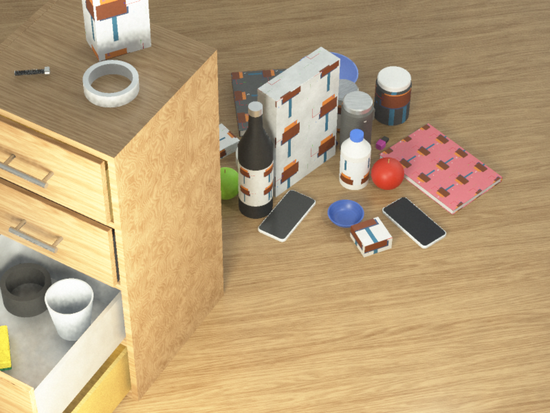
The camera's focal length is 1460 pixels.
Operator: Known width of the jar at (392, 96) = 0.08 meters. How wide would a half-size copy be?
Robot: 0.04 meters
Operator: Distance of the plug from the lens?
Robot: about 3.27 meters
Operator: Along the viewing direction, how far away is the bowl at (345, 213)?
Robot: about 3.14 meters
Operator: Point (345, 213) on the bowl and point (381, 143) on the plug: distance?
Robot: about 0.22 meters
